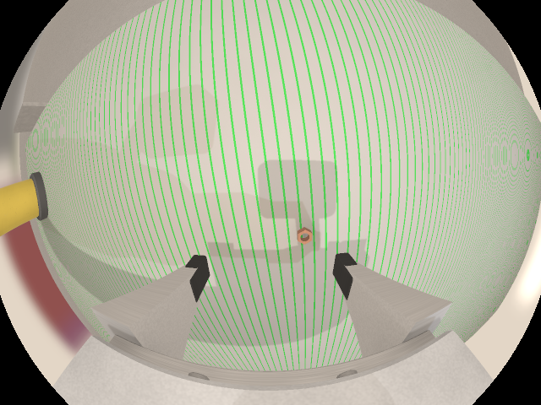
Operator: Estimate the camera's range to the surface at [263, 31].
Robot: Maybe 83 millimeters.
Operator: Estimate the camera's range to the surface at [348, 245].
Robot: Roughly 122 millimeters.
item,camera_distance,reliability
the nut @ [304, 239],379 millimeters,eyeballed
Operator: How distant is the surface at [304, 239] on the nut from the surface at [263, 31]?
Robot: Somewhere around 151 millimeters.
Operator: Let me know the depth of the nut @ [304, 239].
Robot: Roughly 119 millimeters from the viewpoint.
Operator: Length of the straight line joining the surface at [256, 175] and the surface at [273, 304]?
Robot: Just about 112 millimeters.
